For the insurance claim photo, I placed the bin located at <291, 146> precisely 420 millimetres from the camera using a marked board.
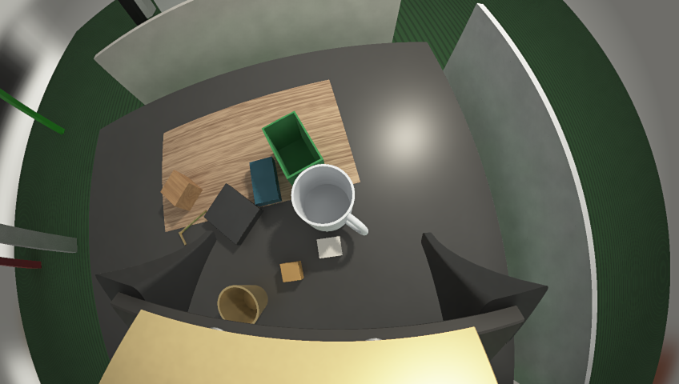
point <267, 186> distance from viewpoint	383 millimetres
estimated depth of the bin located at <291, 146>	420 millimetres
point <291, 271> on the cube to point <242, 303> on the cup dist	109 millimetres
